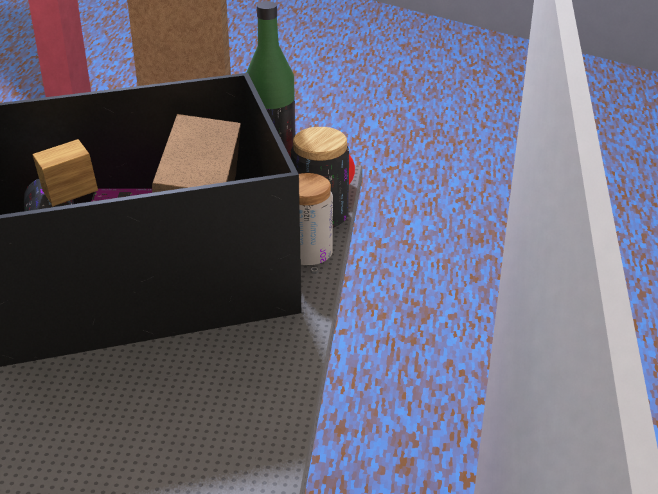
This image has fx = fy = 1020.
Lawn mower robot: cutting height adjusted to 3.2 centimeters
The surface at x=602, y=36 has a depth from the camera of 417.4 centimeters.
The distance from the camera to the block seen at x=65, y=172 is 130.7 centimeters.
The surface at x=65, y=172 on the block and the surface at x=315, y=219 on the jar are 34.5 centimeters apart.
